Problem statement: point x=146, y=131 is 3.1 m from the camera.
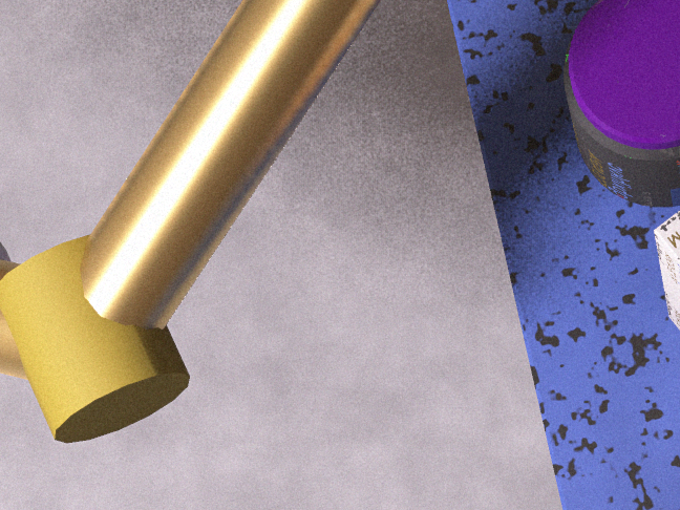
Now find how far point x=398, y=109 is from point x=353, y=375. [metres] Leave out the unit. 0.2
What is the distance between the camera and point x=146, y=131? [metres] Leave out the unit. 3.1
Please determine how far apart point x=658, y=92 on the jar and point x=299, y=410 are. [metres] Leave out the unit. 0.96
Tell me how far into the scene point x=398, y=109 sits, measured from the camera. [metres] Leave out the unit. 3.08
